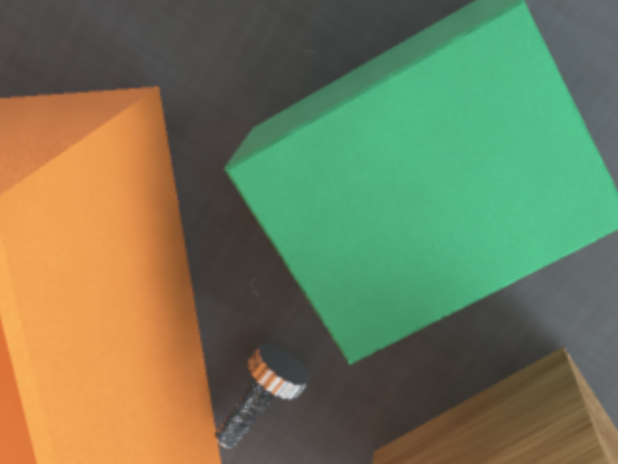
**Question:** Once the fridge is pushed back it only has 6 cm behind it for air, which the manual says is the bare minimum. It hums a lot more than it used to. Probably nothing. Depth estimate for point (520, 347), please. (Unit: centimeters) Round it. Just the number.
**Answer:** 22

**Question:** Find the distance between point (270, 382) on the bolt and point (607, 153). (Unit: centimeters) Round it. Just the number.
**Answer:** 9

